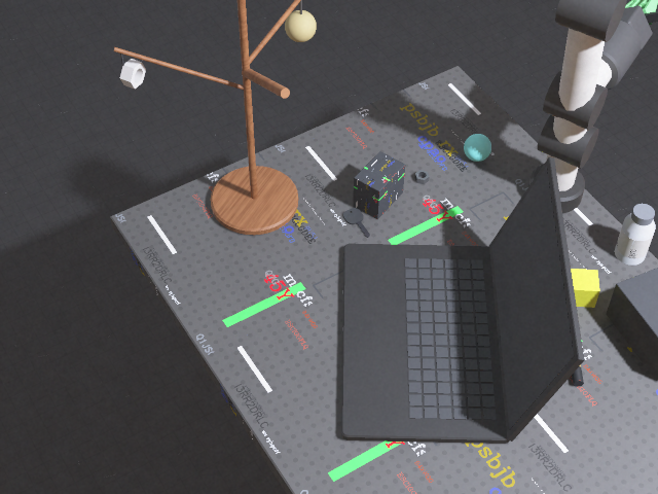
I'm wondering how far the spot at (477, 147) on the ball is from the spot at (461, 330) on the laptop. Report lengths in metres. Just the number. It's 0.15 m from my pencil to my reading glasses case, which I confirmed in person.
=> 0.33
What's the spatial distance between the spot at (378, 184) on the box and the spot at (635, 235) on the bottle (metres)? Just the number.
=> 0.37
